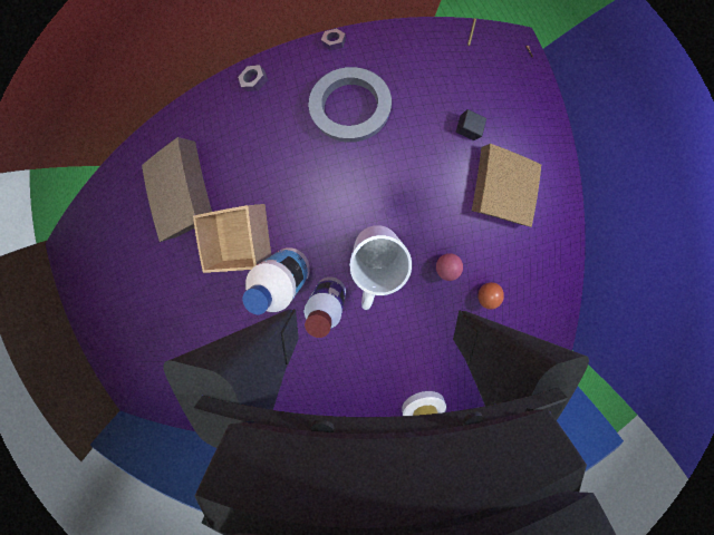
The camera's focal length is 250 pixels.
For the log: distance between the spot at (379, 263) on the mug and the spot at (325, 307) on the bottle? About 0.113 meters.
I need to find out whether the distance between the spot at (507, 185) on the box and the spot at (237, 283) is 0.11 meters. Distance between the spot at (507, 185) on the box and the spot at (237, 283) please Close to 0.448 meters.
